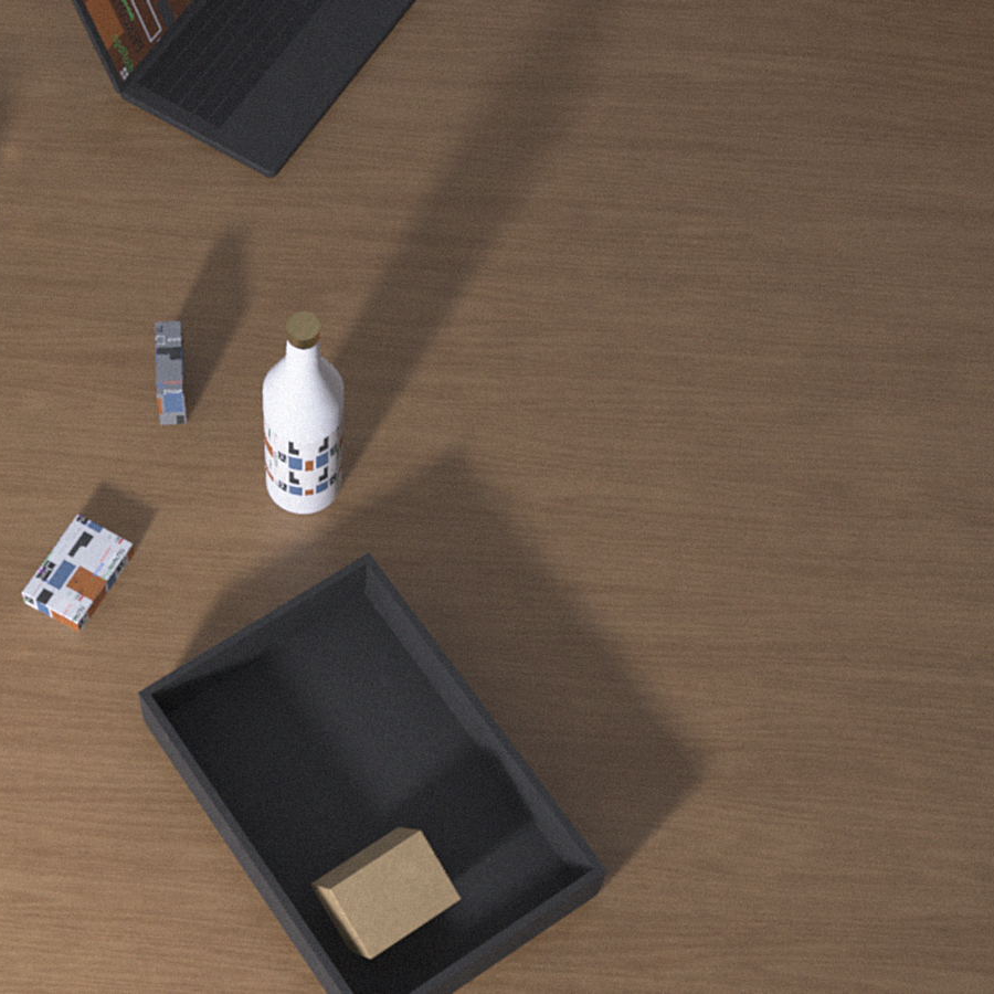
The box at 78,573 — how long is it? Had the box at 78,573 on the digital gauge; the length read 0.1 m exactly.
0.1 m
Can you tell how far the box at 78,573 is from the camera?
2.03 m
